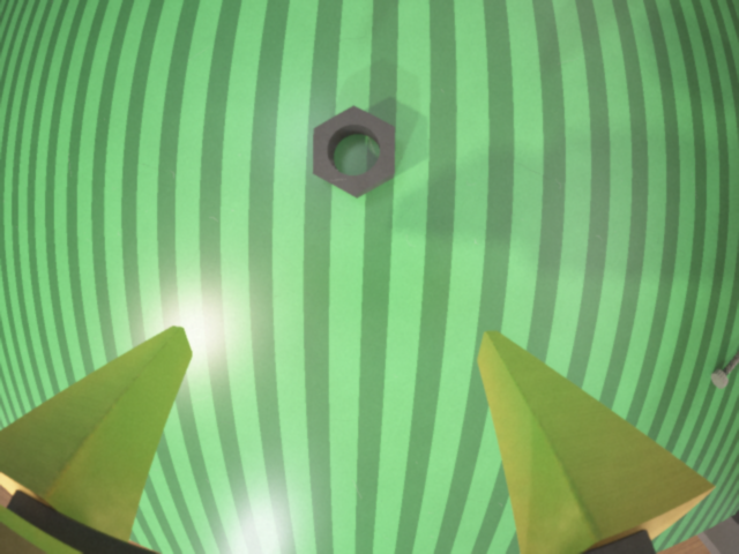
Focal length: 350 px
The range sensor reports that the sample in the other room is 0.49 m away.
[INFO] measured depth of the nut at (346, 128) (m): 0.13
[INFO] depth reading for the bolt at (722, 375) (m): 0.14
